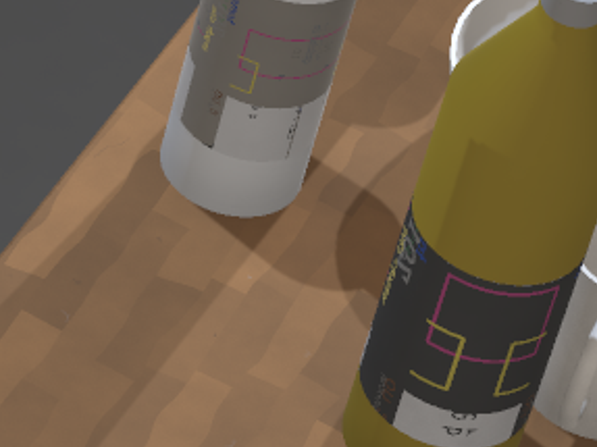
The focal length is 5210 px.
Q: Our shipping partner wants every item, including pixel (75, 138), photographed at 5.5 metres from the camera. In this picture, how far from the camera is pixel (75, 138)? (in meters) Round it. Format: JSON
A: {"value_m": 4.1}
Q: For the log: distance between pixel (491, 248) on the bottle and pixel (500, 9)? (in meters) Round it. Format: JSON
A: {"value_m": 0.4}
